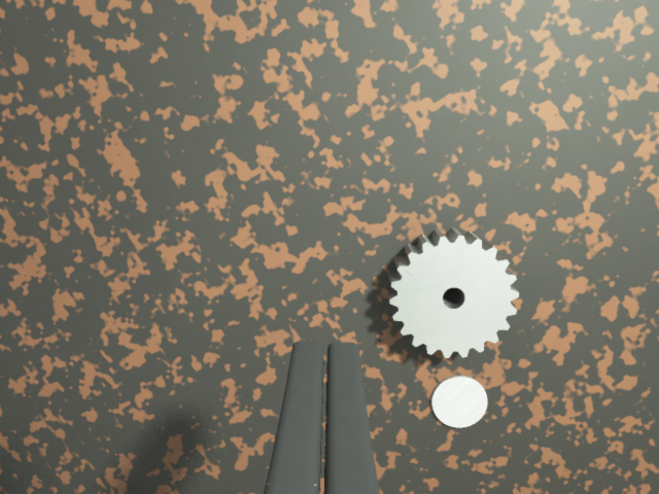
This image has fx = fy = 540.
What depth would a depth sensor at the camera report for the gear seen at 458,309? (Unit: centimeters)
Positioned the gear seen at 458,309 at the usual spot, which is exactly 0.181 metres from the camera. 18.1
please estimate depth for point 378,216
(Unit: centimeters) 19.2
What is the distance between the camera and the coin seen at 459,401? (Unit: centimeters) 20.2
